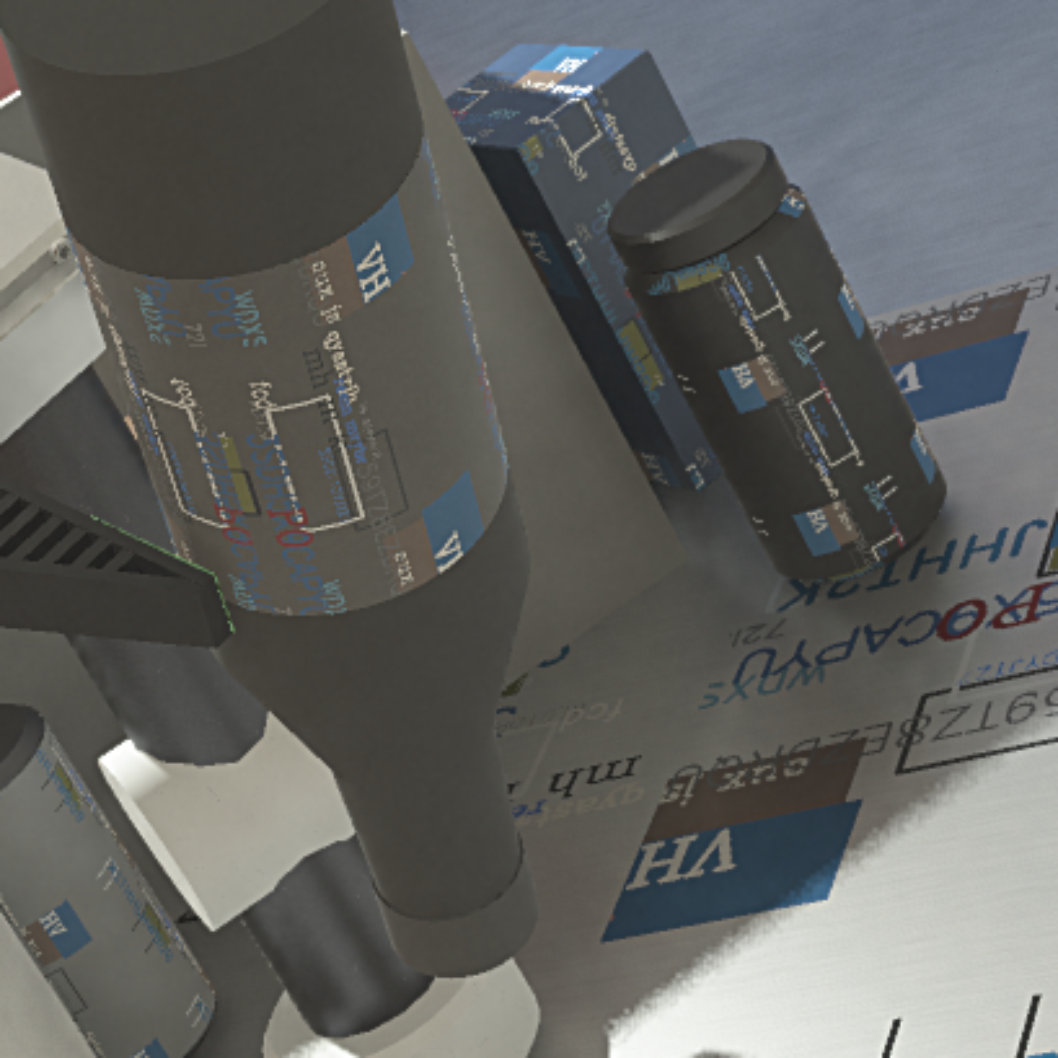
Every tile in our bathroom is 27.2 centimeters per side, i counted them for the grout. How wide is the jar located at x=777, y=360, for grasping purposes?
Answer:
6.5 centimeters
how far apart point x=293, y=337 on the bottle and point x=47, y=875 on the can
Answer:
58.9 centimeters
